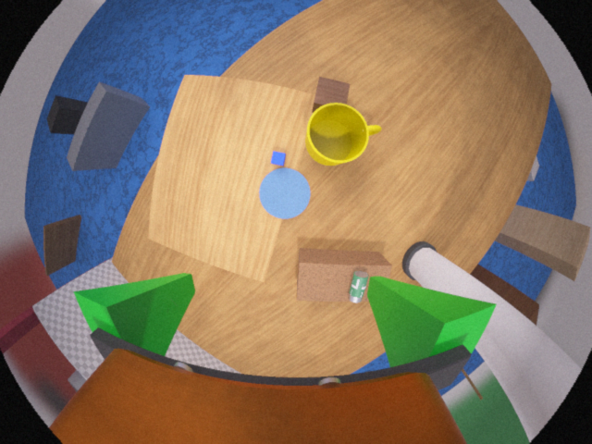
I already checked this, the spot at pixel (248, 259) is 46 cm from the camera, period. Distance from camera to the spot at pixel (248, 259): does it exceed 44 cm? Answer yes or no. Yes
